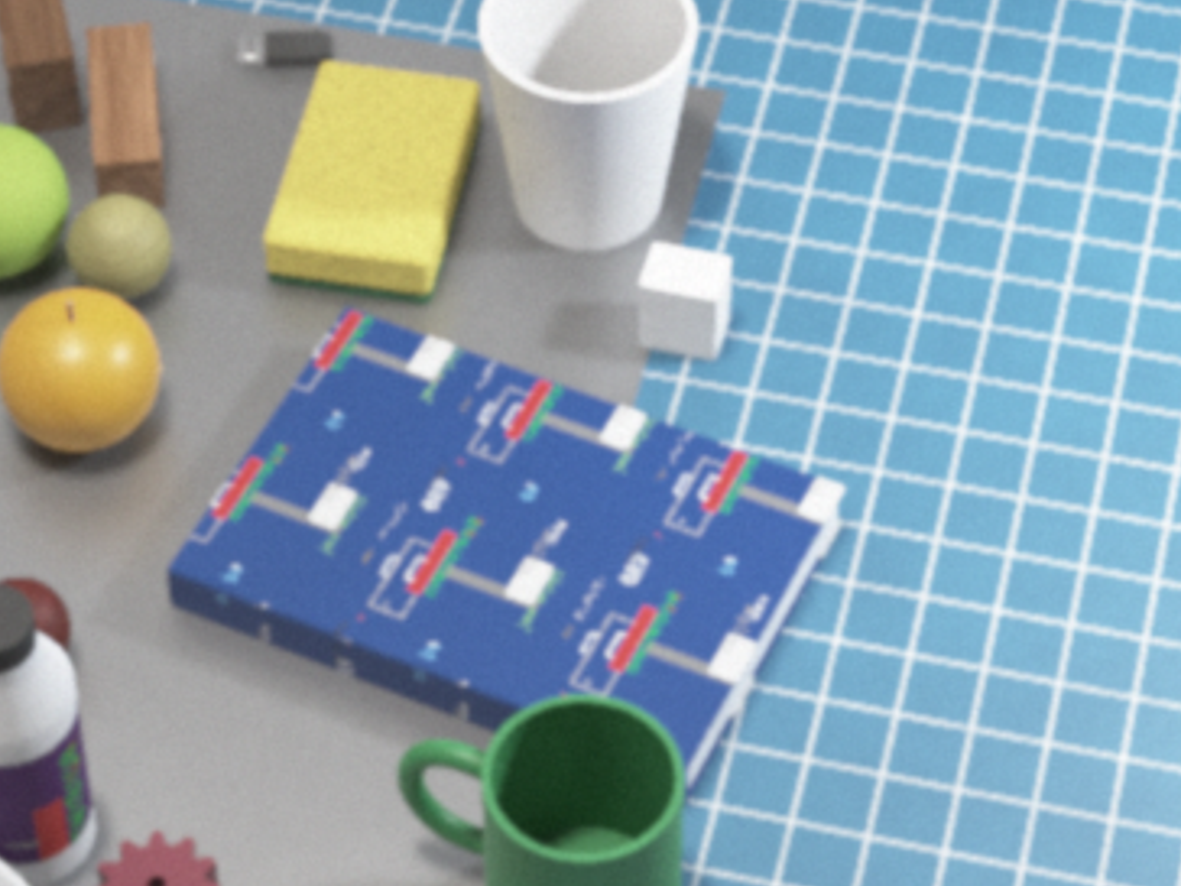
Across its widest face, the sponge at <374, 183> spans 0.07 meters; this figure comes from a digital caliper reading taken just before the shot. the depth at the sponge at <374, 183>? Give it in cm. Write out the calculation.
True span ≈ 7.0 cm (from the question)
Edge pixels: (290, 158), (456, 206)
Span in pixels = √((456 - 290)² + (206 - 158)²) = 173 px
Focal length ≈ 4160 px
Distance from the camera = focal length × true span / span in pixels = 4160 × 7.0 / 173 = 168.3 cm
